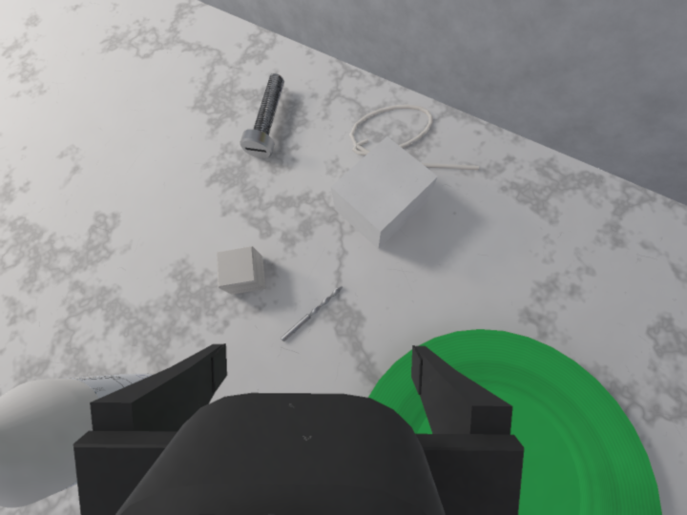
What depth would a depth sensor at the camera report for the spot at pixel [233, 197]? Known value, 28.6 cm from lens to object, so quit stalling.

28.6 cm

